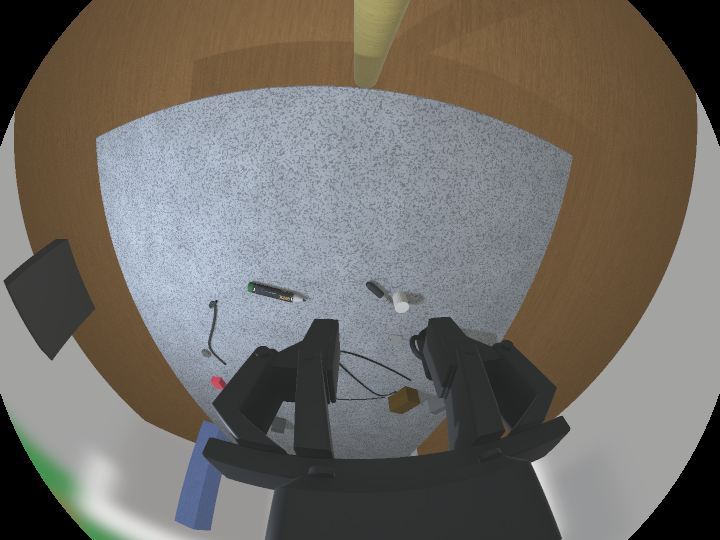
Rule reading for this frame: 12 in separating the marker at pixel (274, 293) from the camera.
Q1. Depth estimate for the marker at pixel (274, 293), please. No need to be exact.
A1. 12 in

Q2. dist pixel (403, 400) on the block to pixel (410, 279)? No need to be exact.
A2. 11 in

